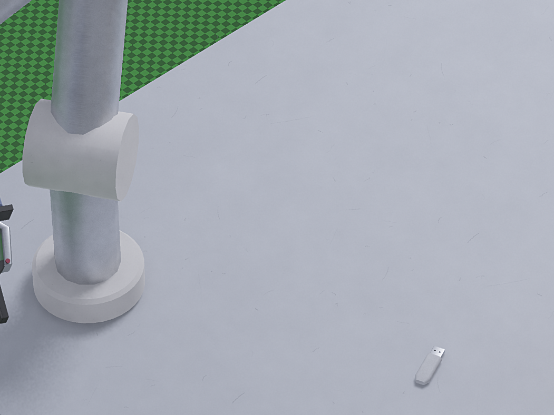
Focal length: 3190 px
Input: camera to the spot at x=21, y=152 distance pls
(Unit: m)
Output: 4.75 metres.
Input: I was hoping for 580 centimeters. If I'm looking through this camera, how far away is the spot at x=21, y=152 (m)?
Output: 4.75 metres.
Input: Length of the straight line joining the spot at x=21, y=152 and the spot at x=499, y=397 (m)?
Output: 1.73 metres.
